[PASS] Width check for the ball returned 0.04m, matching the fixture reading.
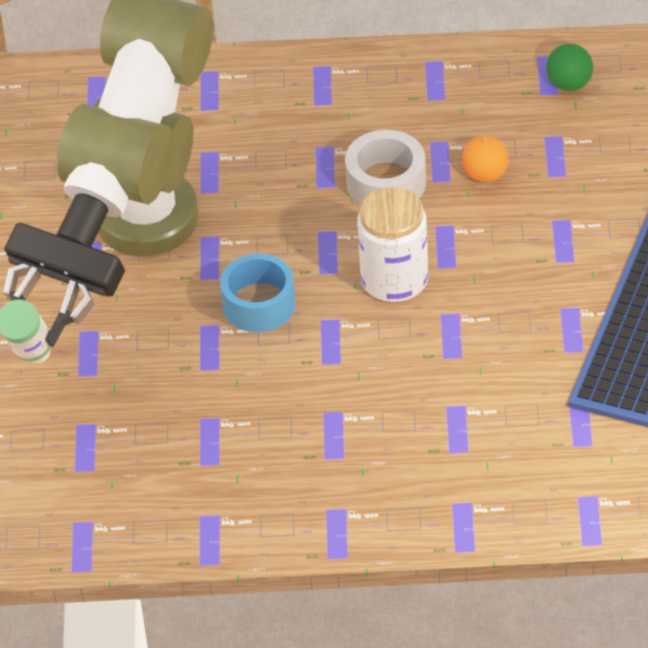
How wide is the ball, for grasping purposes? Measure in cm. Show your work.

Real size = 4.0 cm (given)
No estimate is needed, so the answer is 4.0 cm.
